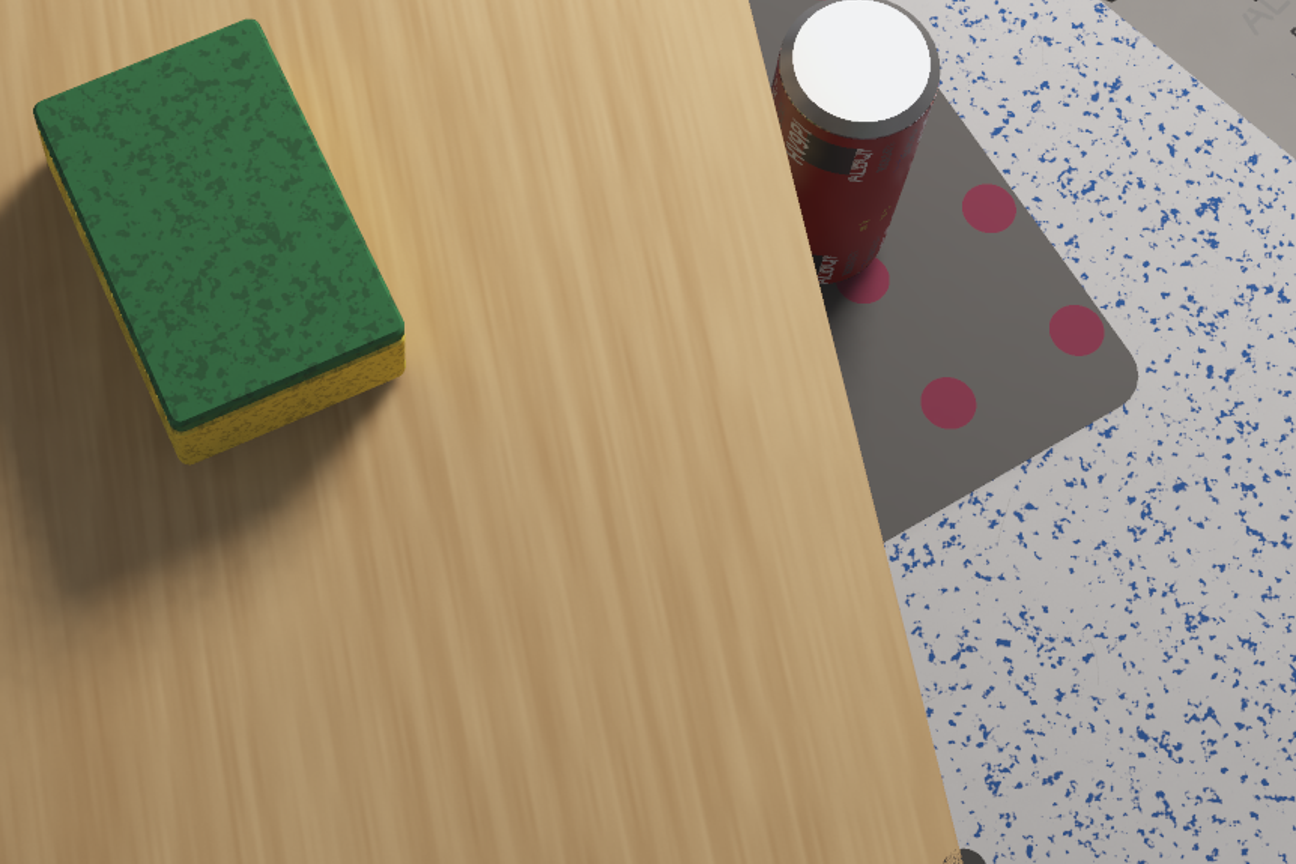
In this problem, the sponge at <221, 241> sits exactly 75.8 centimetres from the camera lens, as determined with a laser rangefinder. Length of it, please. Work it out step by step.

Distance from the camera: about 75.8 cm (your figure)
Endpoints: (144, 59), (303, 417)
Span in pixels = sqrt((303 - 144)^2 + (417 - 59)^2) = 392 px
Focal length: about 2930 px
Real span = distance from the camera * span in pixels / focal length = 75.8 * 392 / 2930 = 10.1 cm
